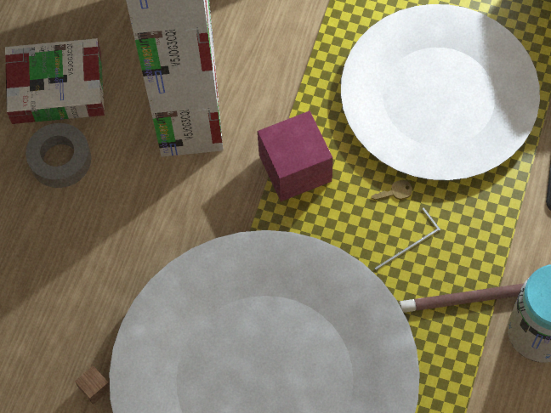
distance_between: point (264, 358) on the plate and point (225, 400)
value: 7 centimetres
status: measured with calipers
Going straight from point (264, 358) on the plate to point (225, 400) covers 7 centimetres.
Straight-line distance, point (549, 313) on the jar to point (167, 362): 46 centimetres.
